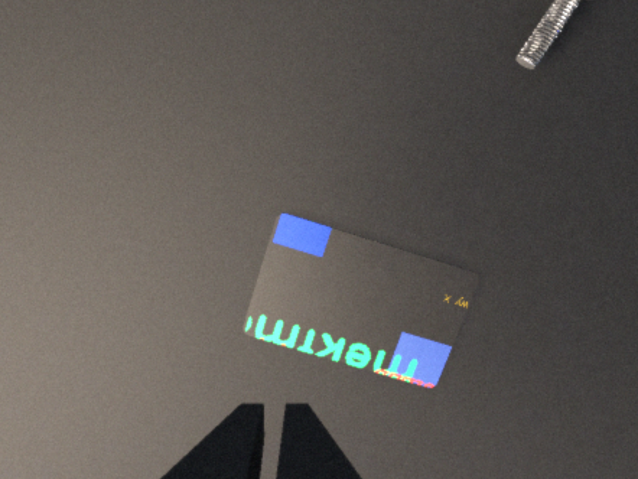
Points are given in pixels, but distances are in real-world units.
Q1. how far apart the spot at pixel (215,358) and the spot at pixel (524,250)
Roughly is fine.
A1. Approximately 13 cm.

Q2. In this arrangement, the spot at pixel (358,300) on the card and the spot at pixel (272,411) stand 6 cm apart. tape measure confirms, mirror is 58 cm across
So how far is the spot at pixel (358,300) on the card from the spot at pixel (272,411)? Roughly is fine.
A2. 6 cm.

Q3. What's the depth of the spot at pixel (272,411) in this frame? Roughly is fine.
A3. Approximately 21 cm.

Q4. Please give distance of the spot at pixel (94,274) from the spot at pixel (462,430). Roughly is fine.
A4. Approximately 16 cm.

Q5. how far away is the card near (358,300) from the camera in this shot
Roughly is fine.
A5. Approximately 19 cm.

